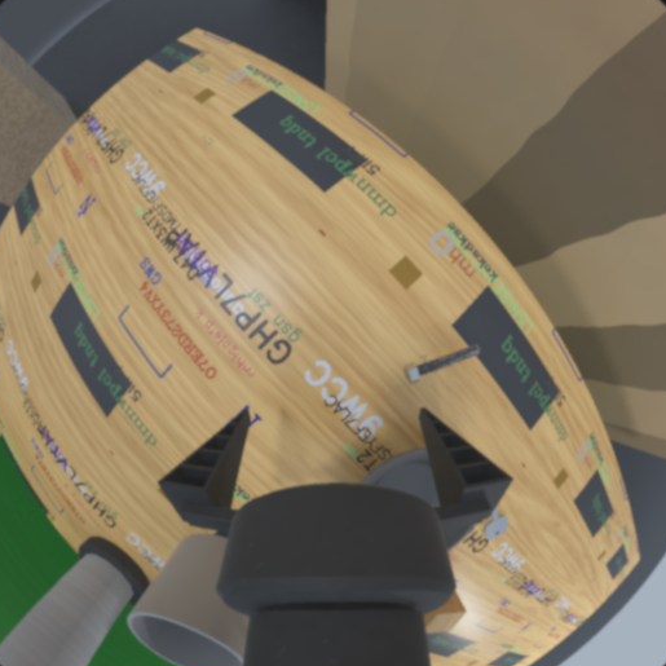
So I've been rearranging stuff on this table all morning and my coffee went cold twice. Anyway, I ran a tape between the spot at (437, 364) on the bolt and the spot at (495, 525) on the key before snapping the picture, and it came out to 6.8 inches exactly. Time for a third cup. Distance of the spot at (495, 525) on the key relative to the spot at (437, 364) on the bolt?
6.8 inches
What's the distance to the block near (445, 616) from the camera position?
about 6.3 inches
